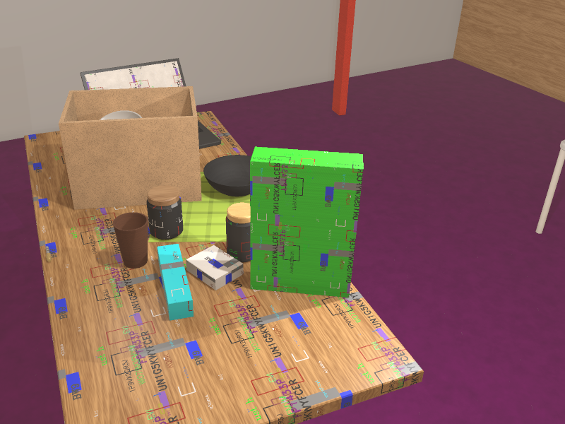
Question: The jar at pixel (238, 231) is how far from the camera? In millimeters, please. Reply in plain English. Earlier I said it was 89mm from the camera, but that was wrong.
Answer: Depth: 1213mm.

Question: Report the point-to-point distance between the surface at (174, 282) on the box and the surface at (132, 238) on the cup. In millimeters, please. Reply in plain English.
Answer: My estimate is 133mm.

